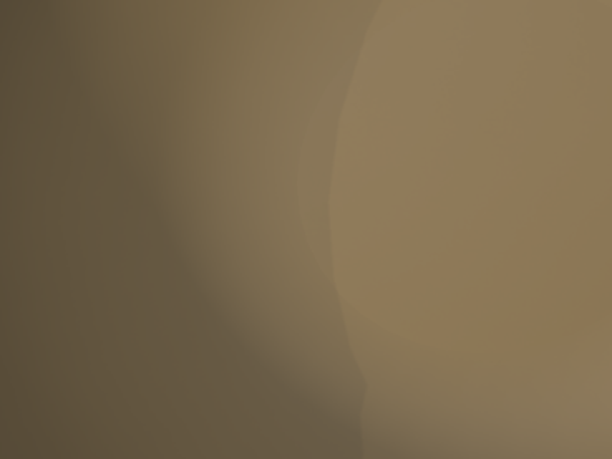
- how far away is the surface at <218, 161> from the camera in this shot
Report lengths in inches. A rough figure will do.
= 6
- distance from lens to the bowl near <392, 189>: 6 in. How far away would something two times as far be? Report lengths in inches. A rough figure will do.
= 12
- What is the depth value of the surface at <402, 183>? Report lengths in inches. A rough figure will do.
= 6
